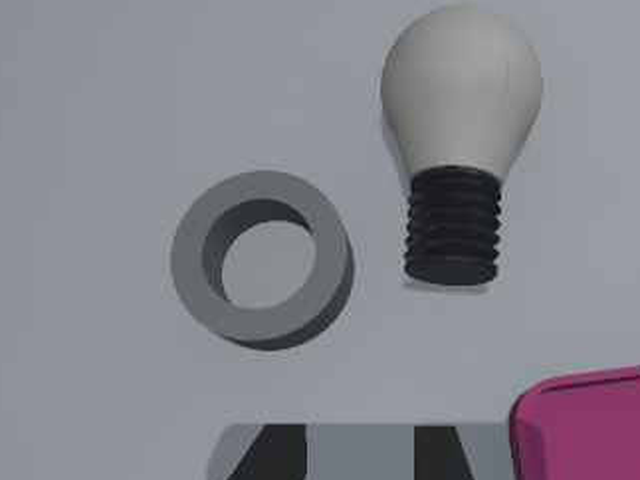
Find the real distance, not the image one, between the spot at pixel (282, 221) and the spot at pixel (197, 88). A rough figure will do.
roughly 6 cm
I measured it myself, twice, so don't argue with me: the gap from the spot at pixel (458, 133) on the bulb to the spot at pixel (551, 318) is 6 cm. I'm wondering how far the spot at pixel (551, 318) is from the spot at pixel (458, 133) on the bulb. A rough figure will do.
6 cm
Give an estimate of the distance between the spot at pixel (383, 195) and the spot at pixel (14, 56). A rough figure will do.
roughly 13 cm
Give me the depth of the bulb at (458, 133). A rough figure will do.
roughly 17 cm
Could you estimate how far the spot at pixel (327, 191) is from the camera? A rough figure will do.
roughly 21 cm
